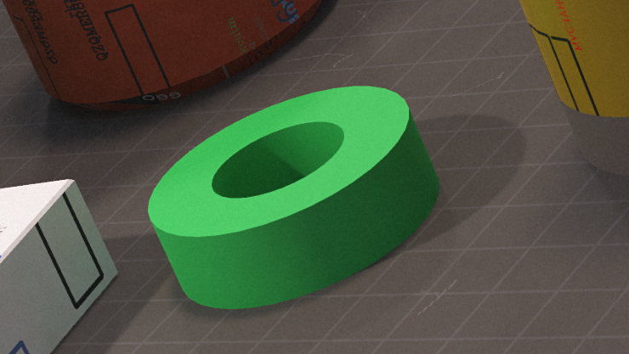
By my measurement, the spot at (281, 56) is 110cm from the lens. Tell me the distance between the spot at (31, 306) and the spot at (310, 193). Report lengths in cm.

8.7

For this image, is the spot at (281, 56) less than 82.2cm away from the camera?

No

